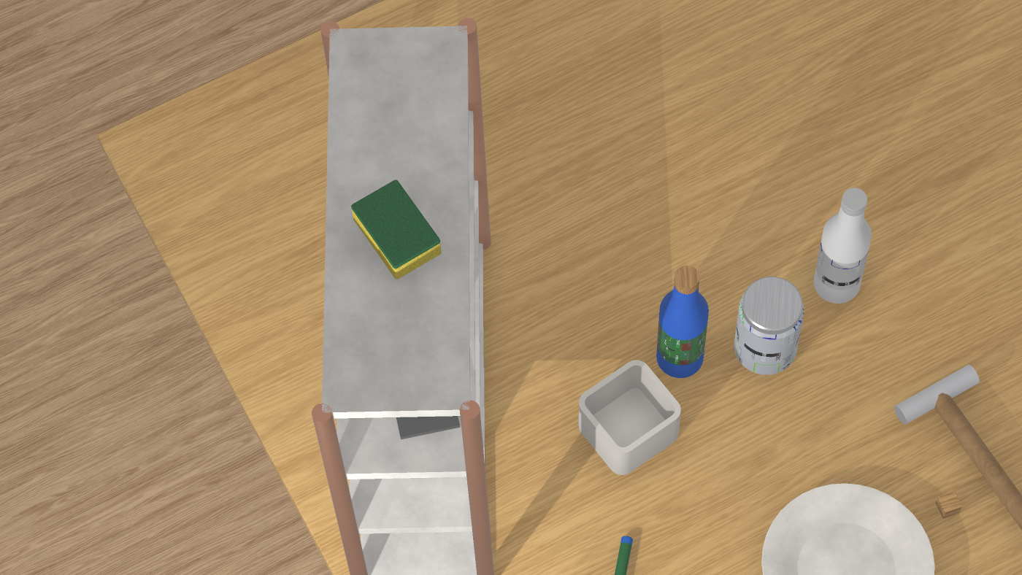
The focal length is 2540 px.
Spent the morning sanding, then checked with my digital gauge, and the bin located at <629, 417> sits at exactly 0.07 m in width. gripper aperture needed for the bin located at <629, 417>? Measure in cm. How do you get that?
Physical size ≈ 7.0 cm, as given
There's nothing to calculate: the width is 7.0 cm.
